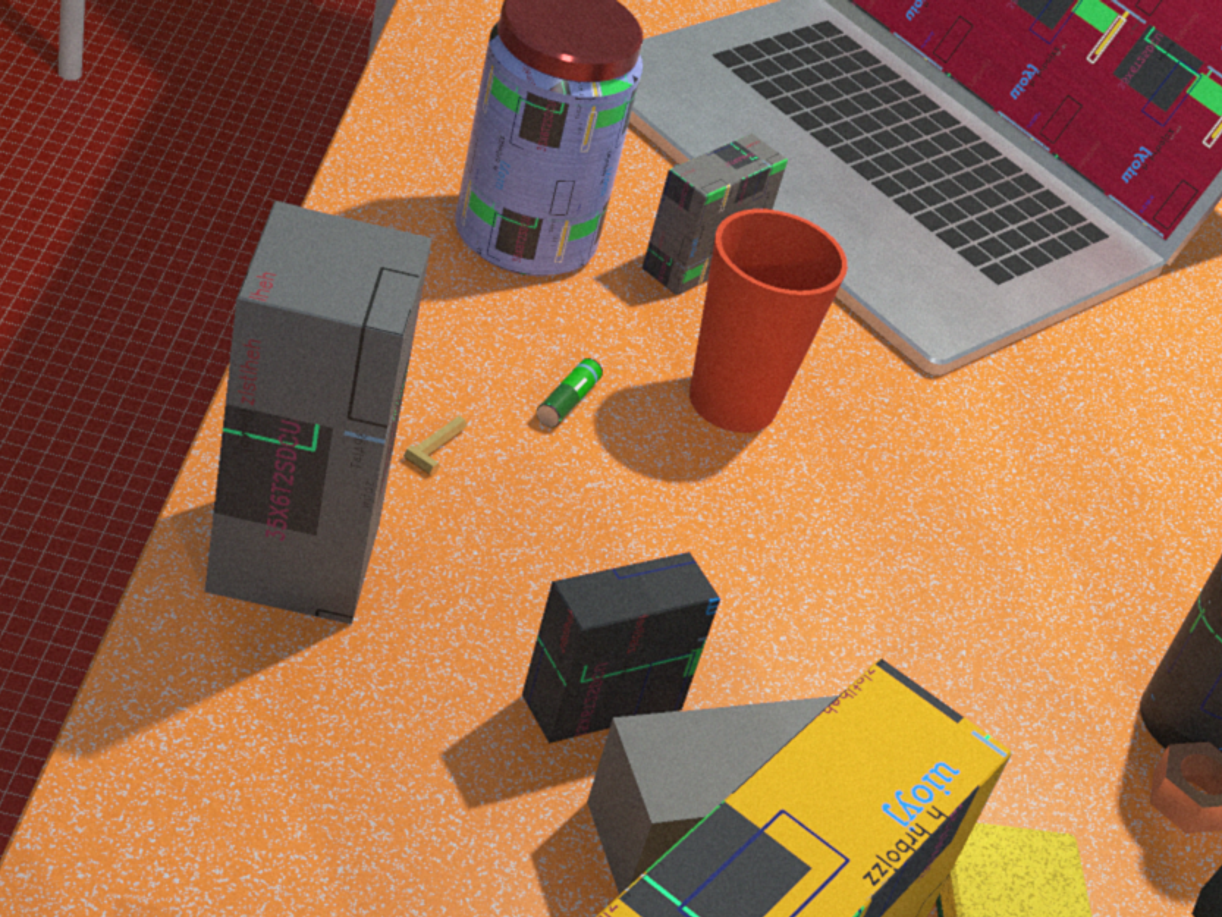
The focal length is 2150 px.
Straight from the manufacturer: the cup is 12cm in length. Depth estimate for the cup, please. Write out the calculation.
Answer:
Actual size = 12.0 cm (given)
Endpoints: (700, 414), (799, 216)
Size in the image = √((799 − 700)² + (414 − 216)²) = 221 px
Distance from the camera = focal length × actual size / size in the image = 2150 × 12.0 / 221 = 116.7 cm
